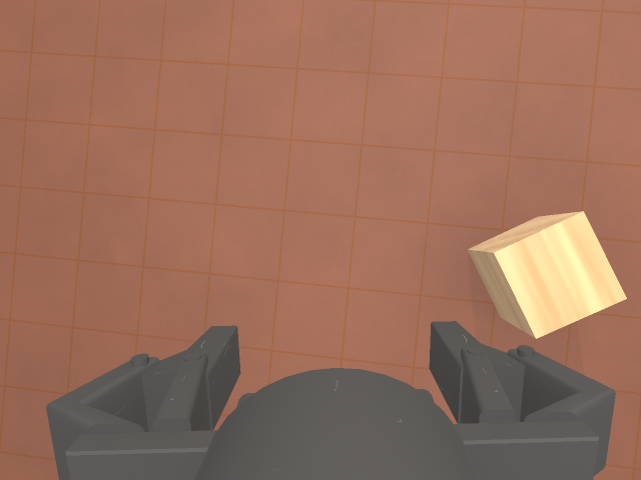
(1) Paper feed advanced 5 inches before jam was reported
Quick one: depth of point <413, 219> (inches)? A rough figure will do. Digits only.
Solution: 7
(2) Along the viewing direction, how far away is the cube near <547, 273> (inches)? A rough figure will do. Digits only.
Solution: 5
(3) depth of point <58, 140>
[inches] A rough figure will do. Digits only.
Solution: 8
